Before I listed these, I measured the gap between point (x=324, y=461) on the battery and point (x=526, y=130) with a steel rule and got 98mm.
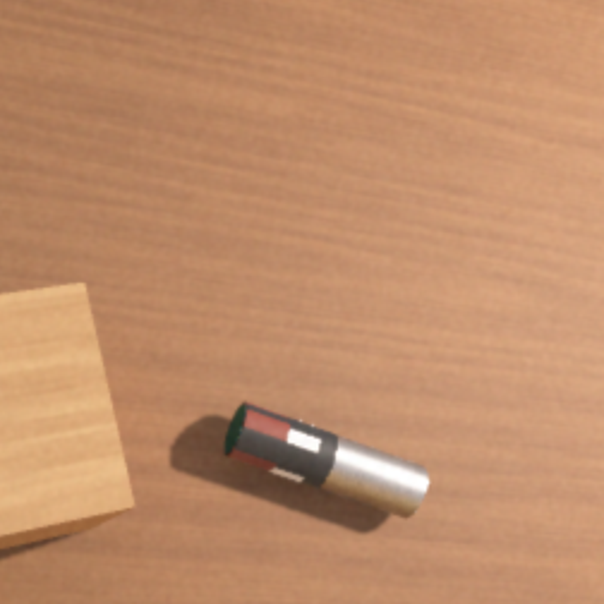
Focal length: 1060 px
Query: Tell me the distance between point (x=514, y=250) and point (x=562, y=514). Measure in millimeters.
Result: 58mm
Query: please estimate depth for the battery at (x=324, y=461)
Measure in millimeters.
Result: 198mm
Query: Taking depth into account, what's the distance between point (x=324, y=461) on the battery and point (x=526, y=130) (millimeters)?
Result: 98mm
